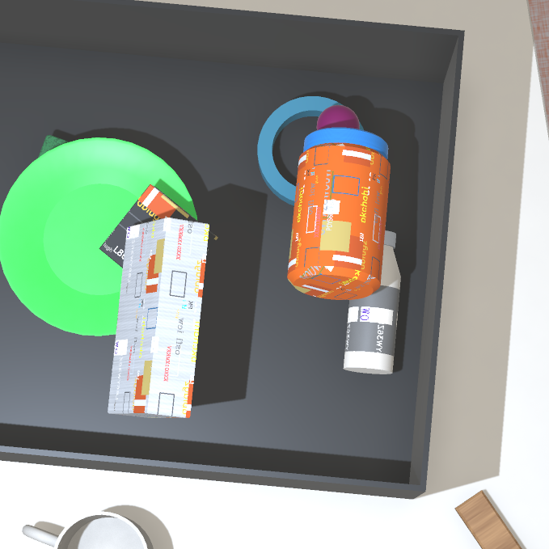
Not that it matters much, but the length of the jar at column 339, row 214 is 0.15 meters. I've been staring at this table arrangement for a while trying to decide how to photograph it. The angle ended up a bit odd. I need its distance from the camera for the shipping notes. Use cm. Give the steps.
Real span ≈ 15.0 cm (as stated)
Edges: (332, 298), (348, 128)
Apparent span = √((348 - 332)² + (298 - 128)²) = 171 px
Focal length ≈ 1970 px
Depth = focal length × real span / apparent span = 1970 × 15.0 / 171 = 172.8 cm
